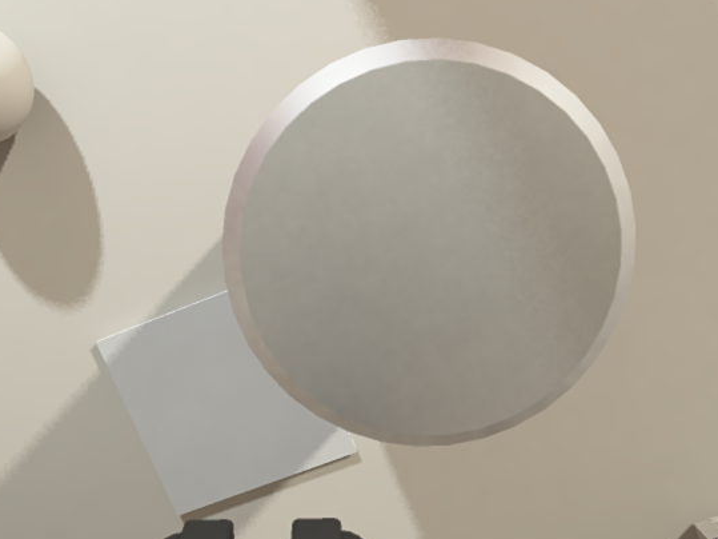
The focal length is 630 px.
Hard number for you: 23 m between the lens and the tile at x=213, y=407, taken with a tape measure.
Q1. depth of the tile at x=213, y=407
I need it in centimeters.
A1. I think there's been a mix-up: it looks like 23 centimetres, not 23 m.

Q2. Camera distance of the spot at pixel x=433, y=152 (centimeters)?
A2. 11 centimetres.

